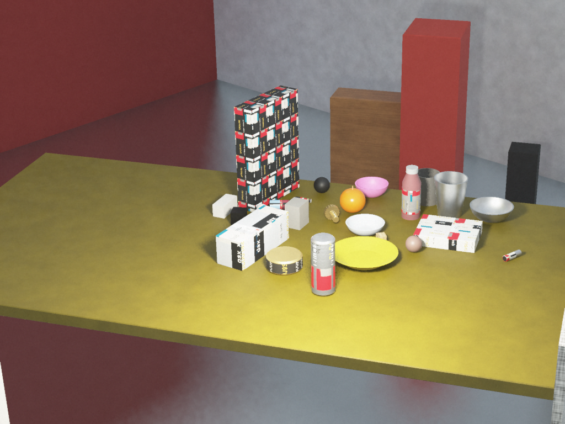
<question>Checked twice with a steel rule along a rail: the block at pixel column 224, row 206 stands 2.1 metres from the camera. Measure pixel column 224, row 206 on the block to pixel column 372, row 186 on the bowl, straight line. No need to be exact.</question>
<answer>The direct distance between pixel column 224, row 206 on the block and pixel column 372, row 186 on the bowl works out to 0.3 metres.</answer>
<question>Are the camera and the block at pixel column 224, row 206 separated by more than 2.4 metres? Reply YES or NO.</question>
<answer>NO.</answer>
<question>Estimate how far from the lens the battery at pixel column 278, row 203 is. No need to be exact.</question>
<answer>The camera is separated from the battery at pixel column 278, row 203 by 2.1 metres.</answer>
